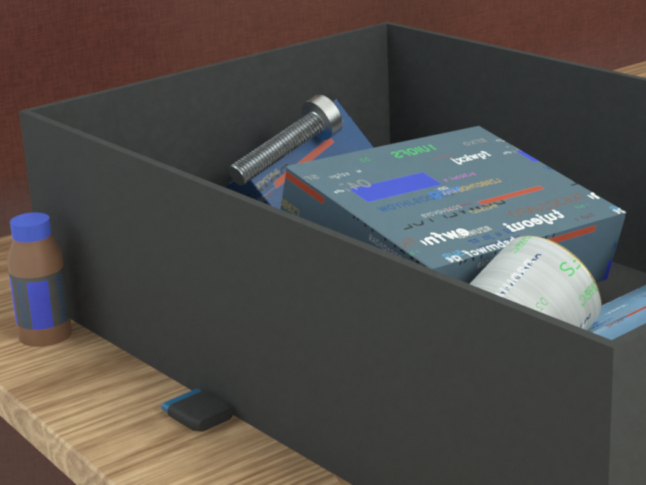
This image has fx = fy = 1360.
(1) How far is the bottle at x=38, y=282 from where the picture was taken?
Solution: Roughly 41.8 inches.
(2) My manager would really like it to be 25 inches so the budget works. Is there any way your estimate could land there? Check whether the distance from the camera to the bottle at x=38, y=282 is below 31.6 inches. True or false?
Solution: false
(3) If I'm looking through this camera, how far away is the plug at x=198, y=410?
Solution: Its depth is about 37.5 inches.
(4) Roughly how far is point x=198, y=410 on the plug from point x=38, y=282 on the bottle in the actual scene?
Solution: I'd say 7.6 inches.
